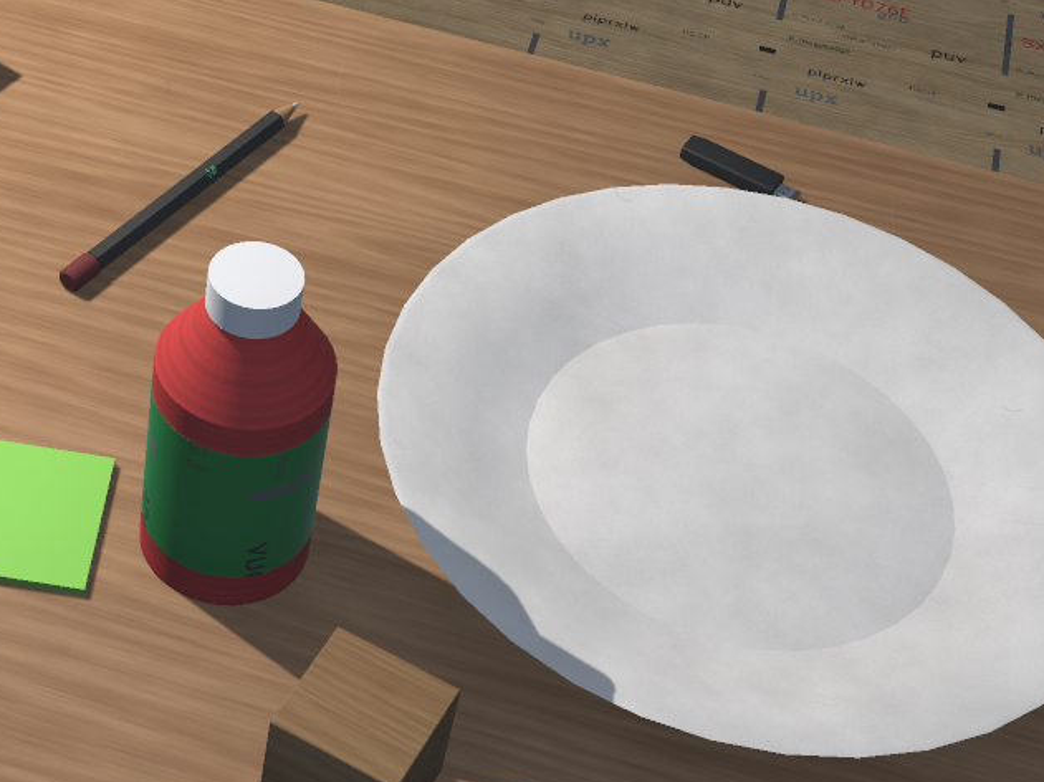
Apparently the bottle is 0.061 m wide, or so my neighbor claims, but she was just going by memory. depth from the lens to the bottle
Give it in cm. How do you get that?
Real size ~ 5.6 cm
Edges: (150, 414), (326, 431)
Apparent size = sqrt((326 - 150)**2 + (431 - 414)**2) = 177 px
Focal length ~ 2380 px
Depth = focal length * real size / apparent size = 2380 * 5.6 / 177 = 75.3 cm
